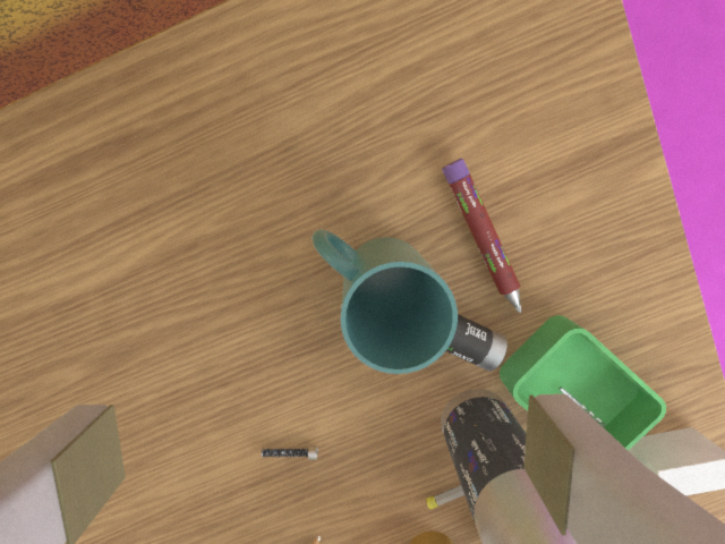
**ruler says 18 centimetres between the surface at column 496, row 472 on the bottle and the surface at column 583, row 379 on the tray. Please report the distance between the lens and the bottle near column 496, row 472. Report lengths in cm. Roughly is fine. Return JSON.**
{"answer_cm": 34}

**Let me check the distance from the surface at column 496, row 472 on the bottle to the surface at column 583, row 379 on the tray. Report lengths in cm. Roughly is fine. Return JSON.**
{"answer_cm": 18}

